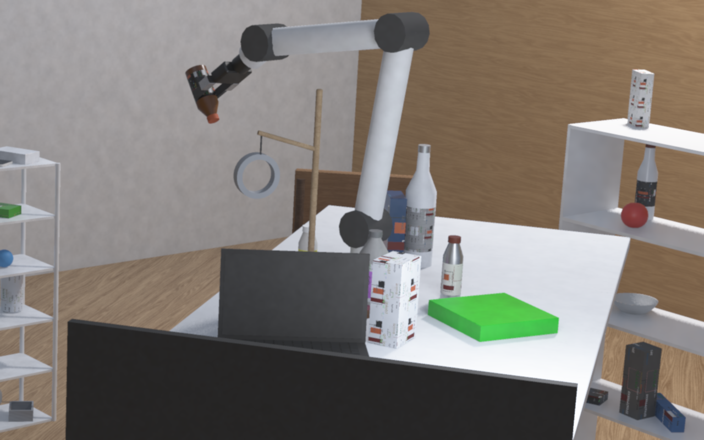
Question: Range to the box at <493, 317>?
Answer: ~3.3 meters.

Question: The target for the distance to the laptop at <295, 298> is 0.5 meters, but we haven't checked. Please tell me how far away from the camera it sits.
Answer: ~3.1 meters.

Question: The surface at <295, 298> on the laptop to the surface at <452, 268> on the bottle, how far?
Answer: ~0.5 meters.

